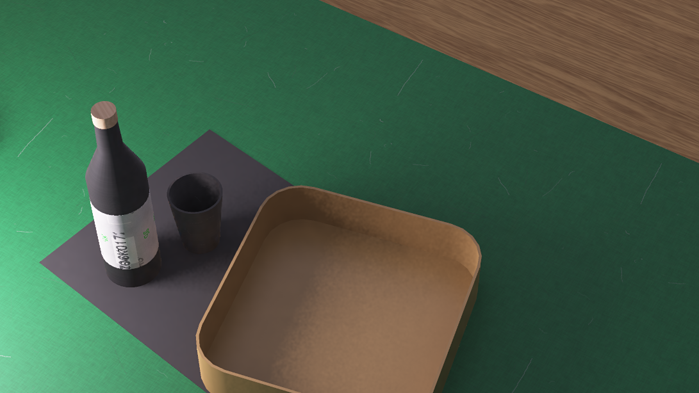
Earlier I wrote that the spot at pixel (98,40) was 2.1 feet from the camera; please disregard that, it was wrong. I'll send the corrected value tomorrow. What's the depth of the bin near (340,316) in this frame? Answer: 6.1 feet
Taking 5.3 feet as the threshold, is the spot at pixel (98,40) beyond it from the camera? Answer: yep
